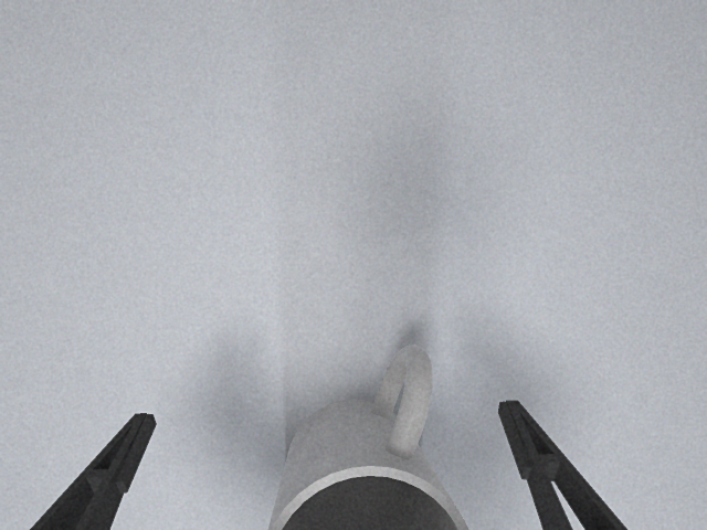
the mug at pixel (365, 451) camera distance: 16.3 cm
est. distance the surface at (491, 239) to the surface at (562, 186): 5 cm
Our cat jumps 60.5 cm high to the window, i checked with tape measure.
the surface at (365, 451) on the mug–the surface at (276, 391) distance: 9.2 cm
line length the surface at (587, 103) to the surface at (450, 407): 18.3 cm
